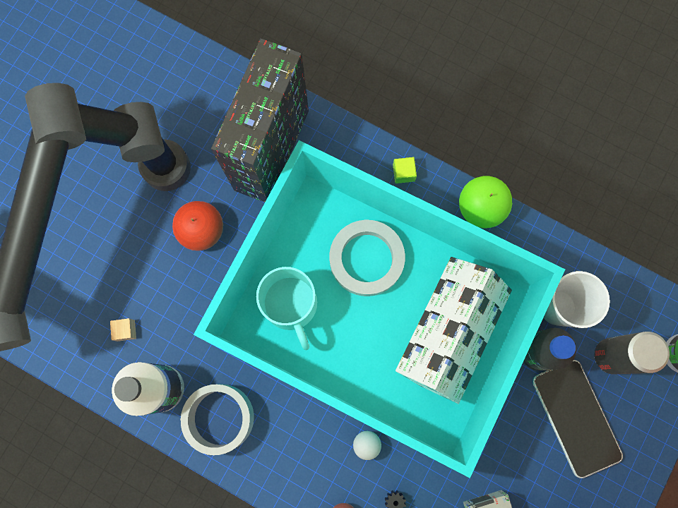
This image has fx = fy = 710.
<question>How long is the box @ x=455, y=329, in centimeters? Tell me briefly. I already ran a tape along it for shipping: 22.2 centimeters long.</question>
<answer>22.2 centimeters, as you mentioned.</answer>
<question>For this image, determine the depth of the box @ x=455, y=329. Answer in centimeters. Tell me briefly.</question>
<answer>116.5 centimeters.</answer>
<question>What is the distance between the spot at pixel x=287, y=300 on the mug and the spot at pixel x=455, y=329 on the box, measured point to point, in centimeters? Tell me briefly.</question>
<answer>31 centimeters</answer>
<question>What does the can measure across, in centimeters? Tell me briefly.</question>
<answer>6.4 centimeters wide.</answer>
